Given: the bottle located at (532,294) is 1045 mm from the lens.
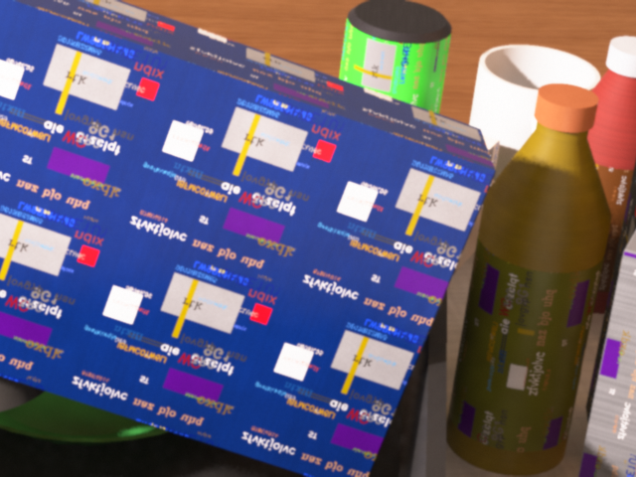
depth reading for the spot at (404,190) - 914 mm
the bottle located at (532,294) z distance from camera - 1045 mm
